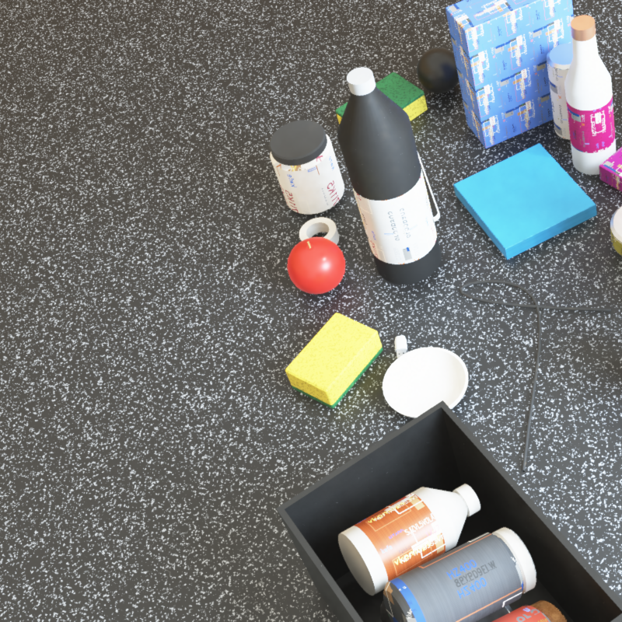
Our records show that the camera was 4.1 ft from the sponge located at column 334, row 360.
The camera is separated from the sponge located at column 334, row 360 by 4.1 ft.
